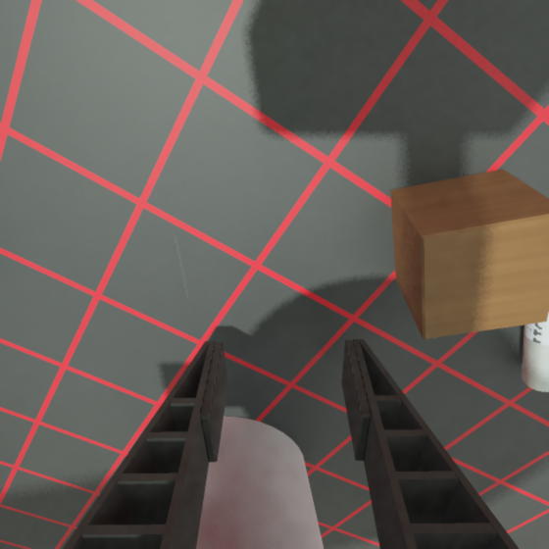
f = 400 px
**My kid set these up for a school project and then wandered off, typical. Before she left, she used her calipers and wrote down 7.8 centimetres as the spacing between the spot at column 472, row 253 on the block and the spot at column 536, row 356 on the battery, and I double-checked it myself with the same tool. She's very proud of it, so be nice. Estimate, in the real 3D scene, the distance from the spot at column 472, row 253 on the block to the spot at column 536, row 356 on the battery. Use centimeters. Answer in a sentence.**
The answer is 7.8 centimetres.

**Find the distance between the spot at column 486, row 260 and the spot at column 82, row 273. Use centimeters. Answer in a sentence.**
It comes to 13.4 centimetres.

